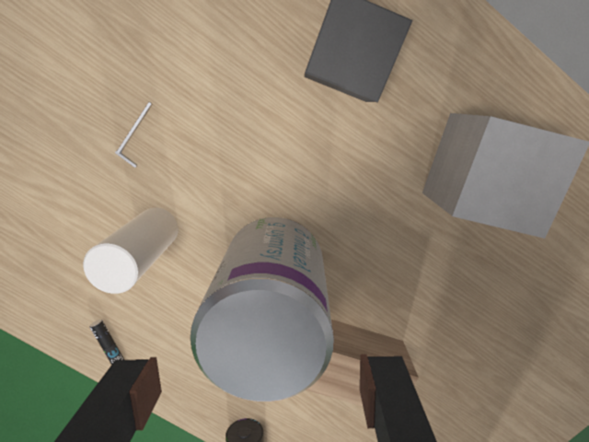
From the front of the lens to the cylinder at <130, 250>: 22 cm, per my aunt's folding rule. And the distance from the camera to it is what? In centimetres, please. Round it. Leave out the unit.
22
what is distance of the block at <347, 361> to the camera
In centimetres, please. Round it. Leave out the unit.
28
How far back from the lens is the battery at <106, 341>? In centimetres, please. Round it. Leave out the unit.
32
